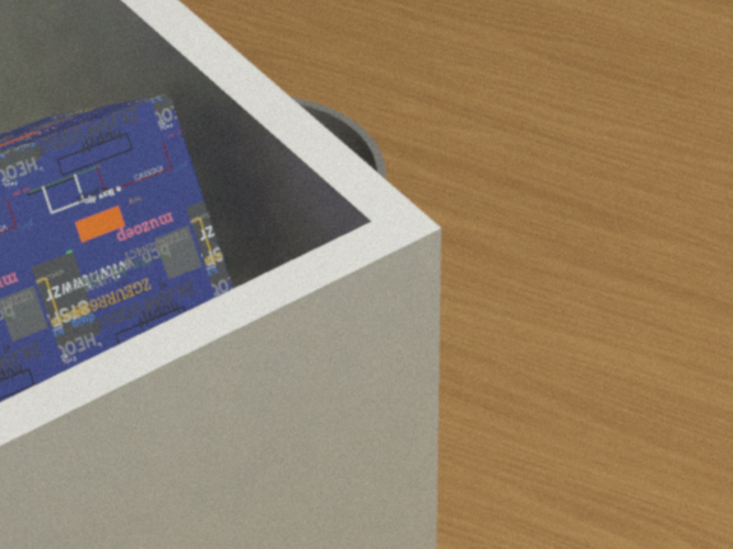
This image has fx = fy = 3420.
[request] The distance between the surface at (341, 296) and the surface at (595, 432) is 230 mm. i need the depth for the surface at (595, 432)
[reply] Around 980 mm
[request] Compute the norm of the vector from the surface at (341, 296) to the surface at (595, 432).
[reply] 230 mm
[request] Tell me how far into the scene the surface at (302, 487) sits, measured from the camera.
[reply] Around 796 mm
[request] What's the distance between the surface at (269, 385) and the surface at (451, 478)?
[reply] Around 207 mm
